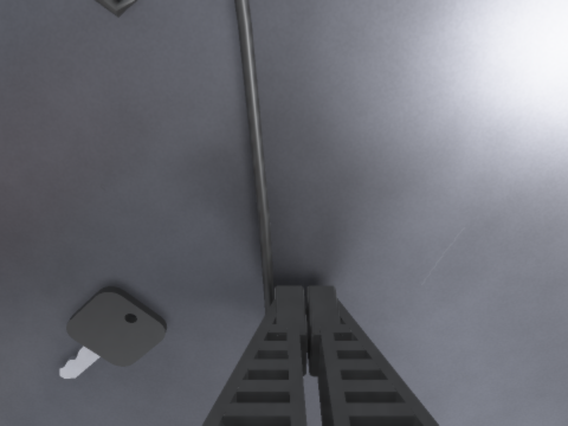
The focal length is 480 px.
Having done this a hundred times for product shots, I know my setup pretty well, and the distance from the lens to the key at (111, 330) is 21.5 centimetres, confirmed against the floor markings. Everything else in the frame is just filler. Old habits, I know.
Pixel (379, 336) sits 22.4 centimetres from the camera.
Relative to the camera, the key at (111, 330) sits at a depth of 21.5 centimetres.
